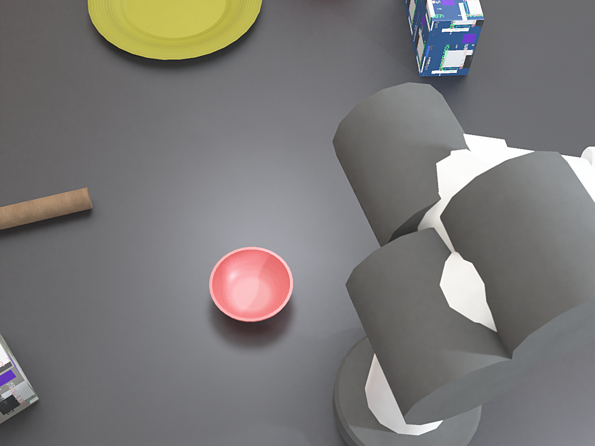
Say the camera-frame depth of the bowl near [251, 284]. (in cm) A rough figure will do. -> Approximately 85 cm.
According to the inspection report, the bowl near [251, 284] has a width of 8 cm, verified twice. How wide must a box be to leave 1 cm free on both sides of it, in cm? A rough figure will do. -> Going by the figure you gave, it's 10 cm.
